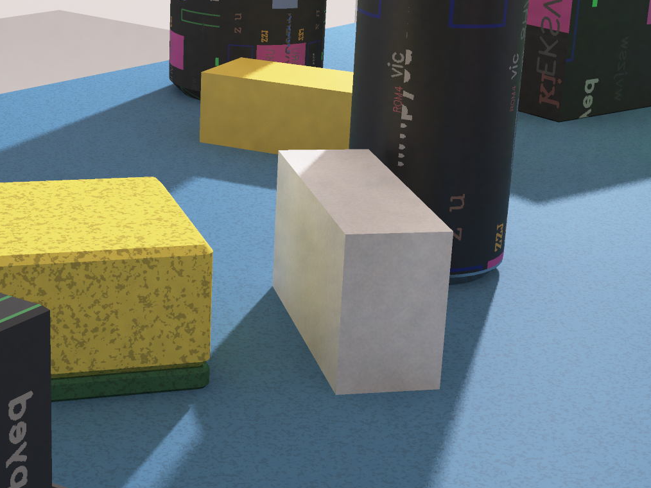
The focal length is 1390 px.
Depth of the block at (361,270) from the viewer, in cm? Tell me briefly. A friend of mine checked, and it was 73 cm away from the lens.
73 cm from the camera.
